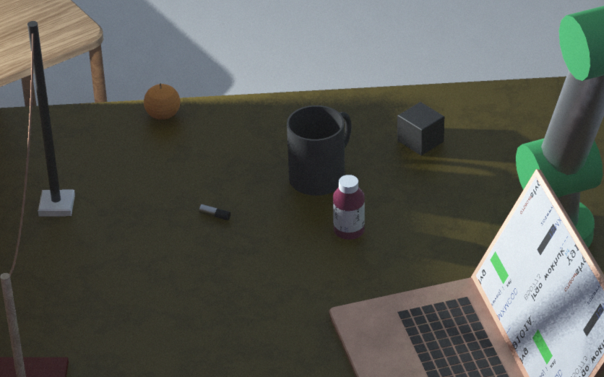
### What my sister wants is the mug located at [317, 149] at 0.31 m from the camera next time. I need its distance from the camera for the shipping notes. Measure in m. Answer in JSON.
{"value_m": 3.17}

